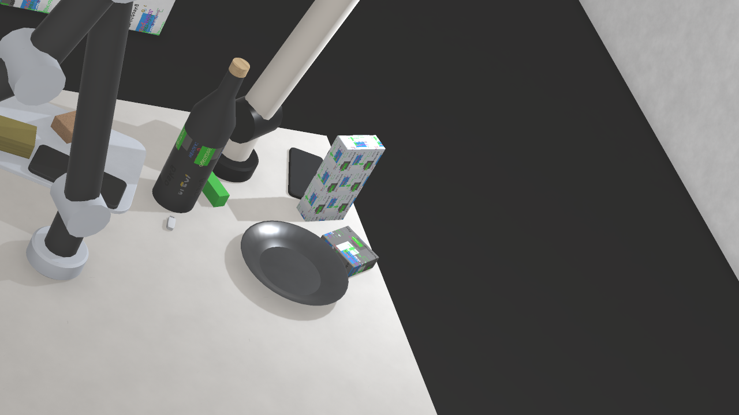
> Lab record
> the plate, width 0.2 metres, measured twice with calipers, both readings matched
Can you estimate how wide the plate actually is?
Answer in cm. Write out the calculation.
True size ≈ 20.0 cm (your figure)
No estimate is needed, so the answer is 20.0 cm.
